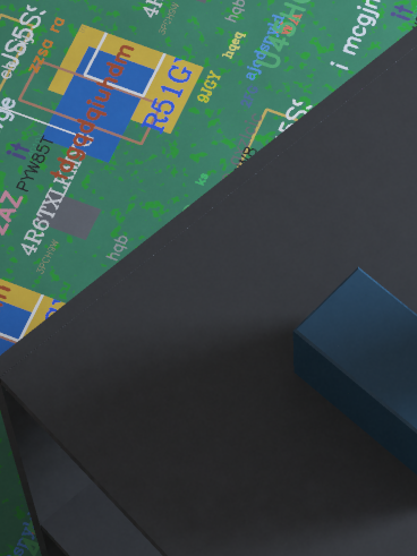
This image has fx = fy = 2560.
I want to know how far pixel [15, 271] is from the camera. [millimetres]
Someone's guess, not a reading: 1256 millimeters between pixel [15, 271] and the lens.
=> 1657 millimeters
